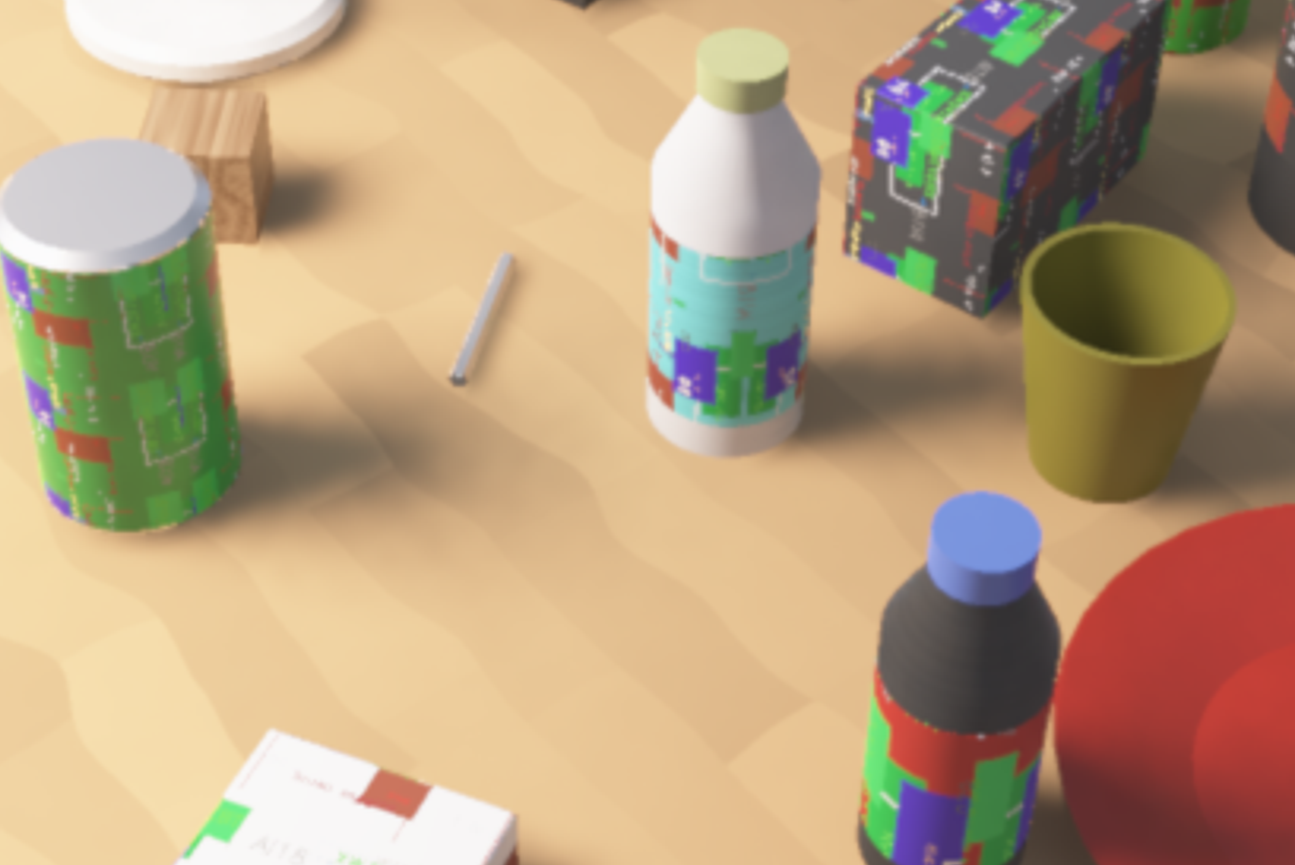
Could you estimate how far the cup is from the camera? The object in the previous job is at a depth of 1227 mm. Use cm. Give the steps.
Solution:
True size ≈ 9.6 cm
Endpoints: (1130, 226), (1130, 499)
Size in the image = 499 - 226 = 273 px
Focal length ≈ 2390 px
Depth = focal length × true size / size in the image = 2390 × 9.6 / 273 = 84.0 cm
